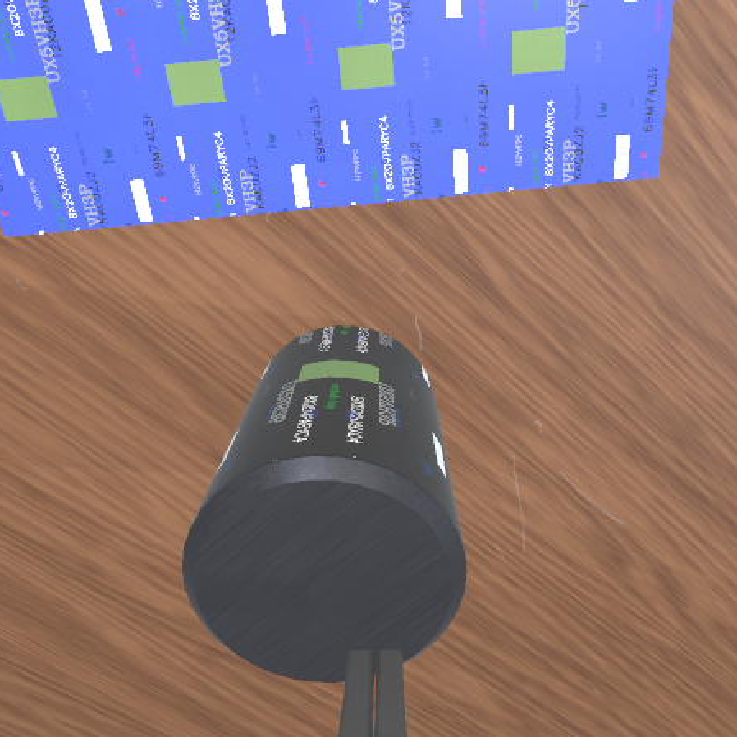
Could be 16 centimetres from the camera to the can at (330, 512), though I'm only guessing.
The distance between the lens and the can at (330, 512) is 14.5 centimetres.
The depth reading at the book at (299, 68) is 19.7 centimetres.
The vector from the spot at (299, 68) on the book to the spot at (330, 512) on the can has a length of 14.1 centimetres.
